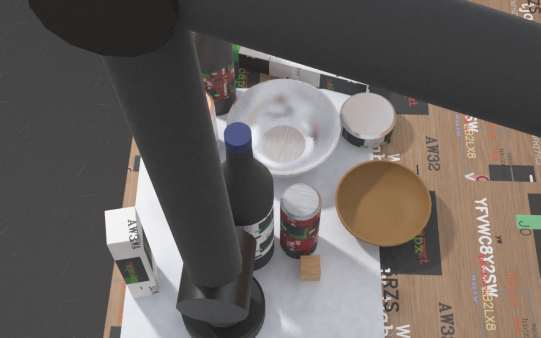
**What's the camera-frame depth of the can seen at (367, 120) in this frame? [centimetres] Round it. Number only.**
113

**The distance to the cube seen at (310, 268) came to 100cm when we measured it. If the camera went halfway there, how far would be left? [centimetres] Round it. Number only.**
50

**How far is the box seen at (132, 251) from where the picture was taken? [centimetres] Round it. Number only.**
88

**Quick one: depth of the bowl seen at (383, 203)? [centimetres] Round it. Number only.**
107

